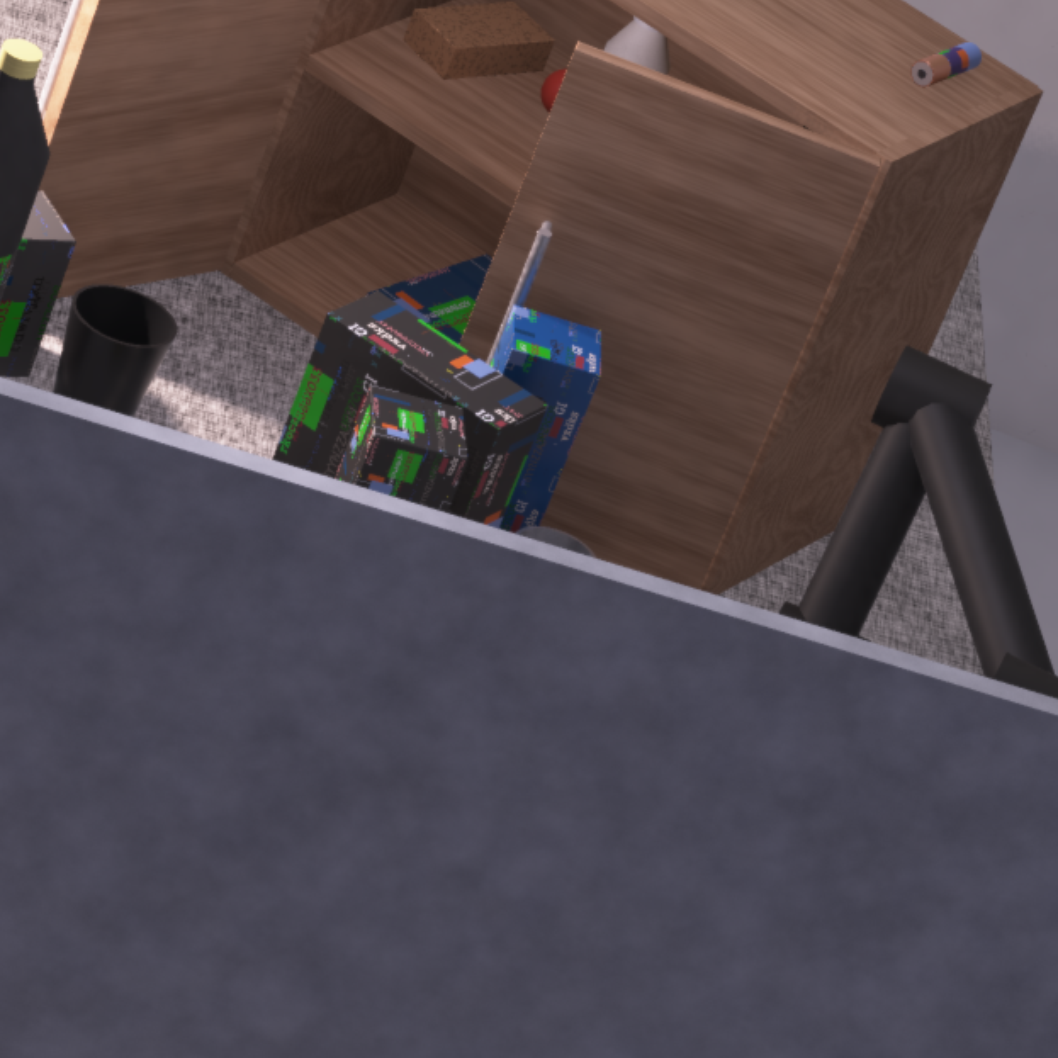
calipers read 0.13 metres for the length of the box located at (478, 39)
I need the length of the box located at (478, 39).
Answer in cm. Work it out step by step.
Real size = 13.0 cm (your figure)
So the length is 13.0 cm.
